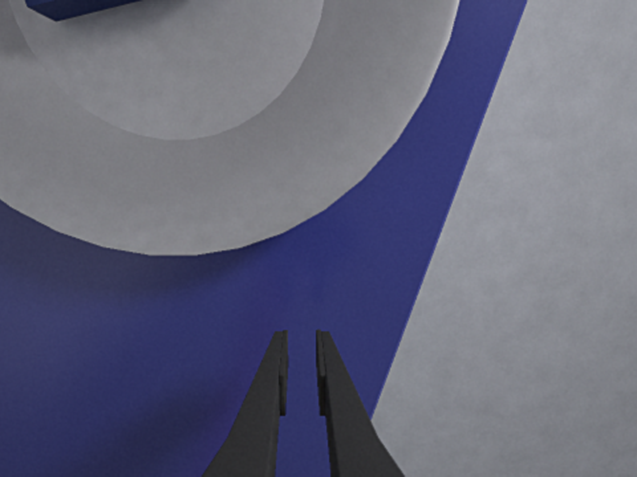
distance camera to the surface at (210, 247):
14.4 centimetres
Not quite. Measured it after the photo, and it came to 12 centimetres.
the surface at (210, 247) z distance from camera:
12 centimetres
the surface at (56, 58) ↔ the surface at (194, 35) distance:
4.8 centimetres
